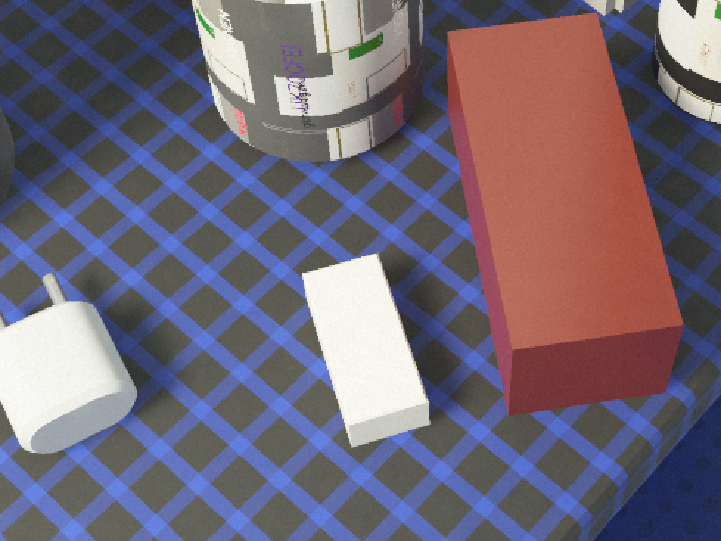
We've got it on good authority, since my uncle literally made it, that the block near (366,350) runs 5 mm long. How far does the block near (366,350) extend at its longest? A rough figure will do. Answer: I think there's been a mix-up: it looks like 5 cm, not 5 mm.
